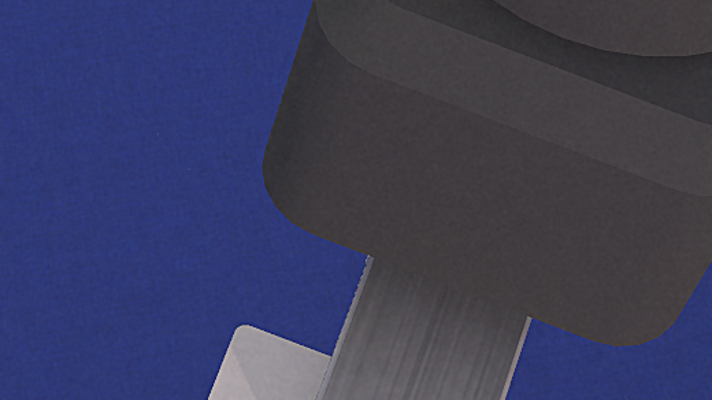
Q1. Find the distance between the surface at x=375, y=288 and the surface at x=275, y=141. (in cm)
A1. 1.9

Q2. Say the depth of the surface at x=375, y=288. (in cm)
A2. 29.9

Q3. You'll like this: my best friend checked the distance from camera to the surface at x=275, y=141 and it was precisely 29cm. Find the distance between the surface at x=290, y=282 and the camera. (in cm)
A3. 162.1

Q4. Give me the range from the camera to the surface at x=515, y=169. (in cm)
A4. 27.4

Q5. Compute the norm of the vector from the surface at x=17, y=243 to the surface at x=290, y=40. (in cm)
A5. 19.6

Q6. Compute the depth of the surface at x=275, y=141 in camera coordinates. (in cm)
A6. 29

